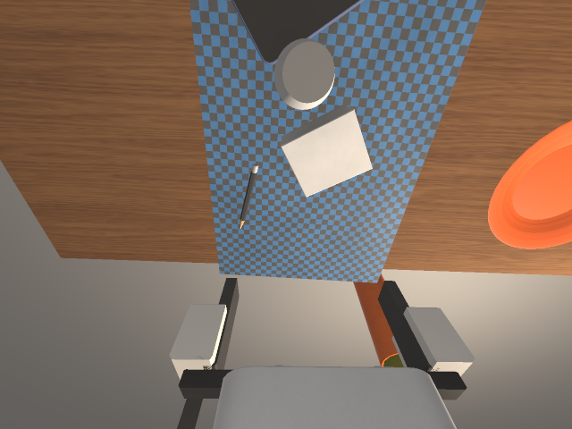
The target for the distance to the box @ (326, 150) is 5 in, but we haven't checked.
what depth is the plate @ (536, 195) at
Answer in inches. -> 11.8
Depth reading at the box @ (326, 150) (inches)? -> 8.8
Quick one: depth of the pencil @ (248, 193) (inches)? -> 11.8
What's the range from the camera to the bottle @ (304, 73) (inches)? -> 5
